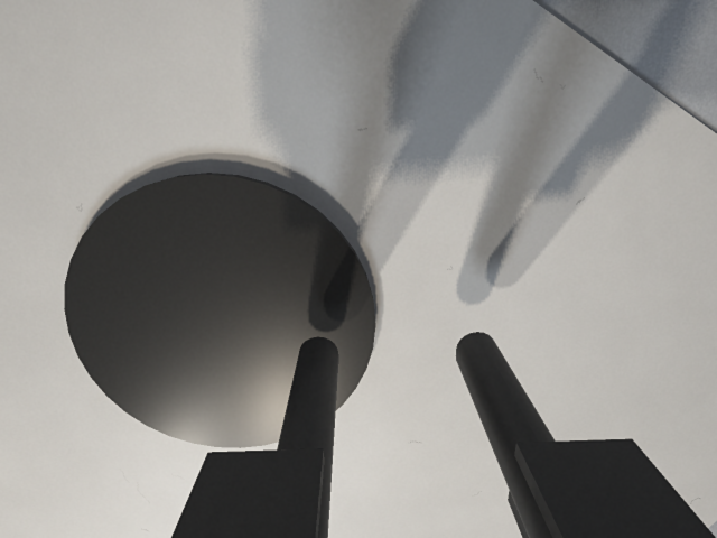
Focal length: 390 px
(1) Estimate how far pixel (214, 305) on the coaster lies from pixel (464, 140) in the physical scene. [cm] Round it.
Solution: 8
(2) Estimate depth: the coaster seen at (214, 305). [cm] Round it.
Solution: 12
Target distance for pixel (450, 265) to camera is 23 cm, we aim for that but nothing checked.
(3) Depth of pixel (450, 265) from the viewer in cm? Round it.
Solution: 12
